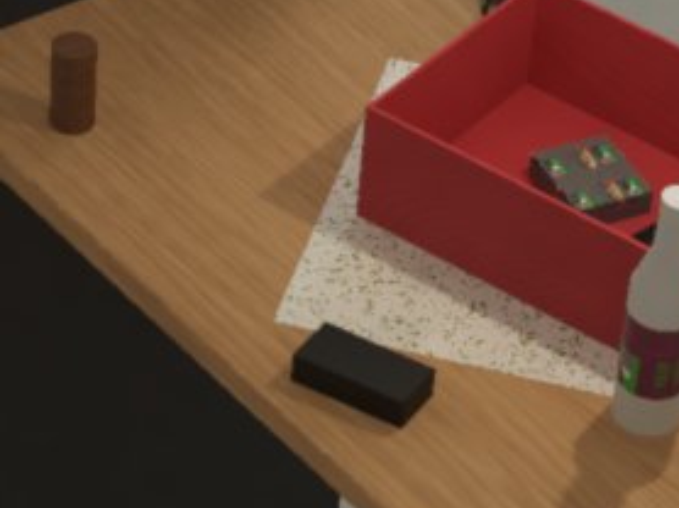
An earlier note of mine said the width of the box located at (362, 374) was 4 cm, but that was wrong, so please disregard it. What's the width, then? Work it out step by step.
Depth ≈ 319.6 cm
Edges: (349, 403), (375, 345)
Size in the image = √((375 - 349)² + (403 - 345)²) = 64 px
Focal length ≈ 3880 px
Actual size = depth × size in the image / focal length = 319.6 × 64 / 3880 = 5.3 cm
